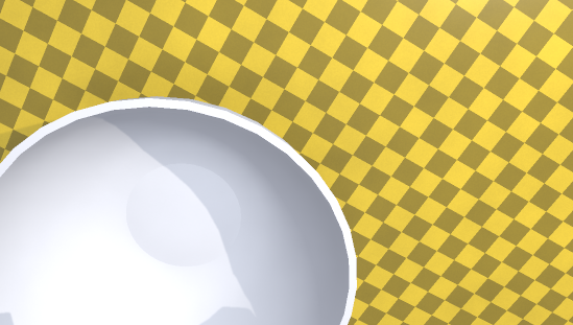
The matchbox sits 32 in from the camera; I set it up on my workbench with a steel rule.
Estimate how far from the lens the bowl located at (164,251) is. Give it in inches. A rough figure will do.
9
